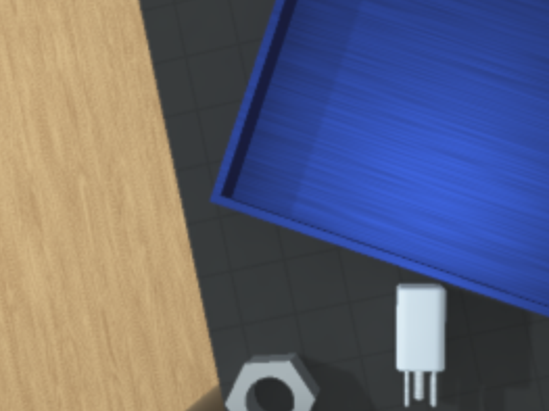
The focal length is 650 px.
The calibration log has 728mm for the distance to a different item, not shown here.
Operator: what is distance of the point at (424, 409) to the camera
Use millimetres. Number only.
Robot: 323
